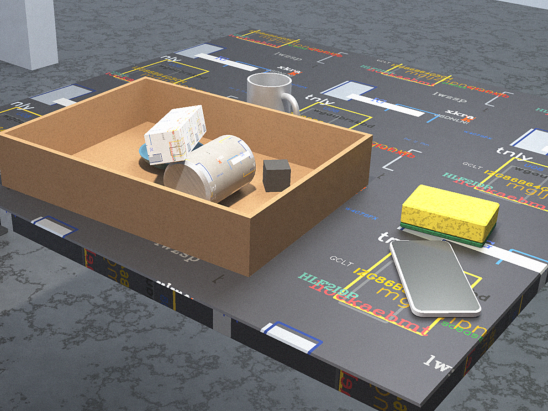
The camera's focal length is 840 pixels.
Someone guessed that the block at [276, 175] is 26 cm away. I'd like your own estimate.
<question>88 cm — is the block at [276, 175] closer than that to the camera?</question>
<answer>no</answer>
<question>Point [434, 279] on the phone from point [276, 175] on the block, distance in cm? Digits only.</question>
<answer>28</answer>
